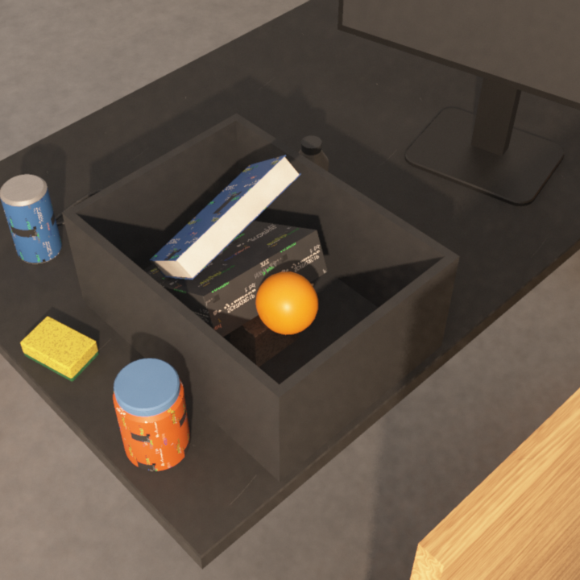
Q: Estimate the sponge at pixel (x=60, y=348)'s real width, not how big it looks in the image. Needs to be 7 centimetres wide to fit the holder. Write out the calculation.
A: Distance from the camera: about 119.5 cm
Edge pixels: (48, 368), (70, 328)
Span in the image = sqrt((70 - 48)^2 + (368 - 328)^2) = 46 px
Focal length: about 900 px
Physical span = distance from the camera * span in the image / focal length = 119.5 * 46 / 900 = 6.1 cm
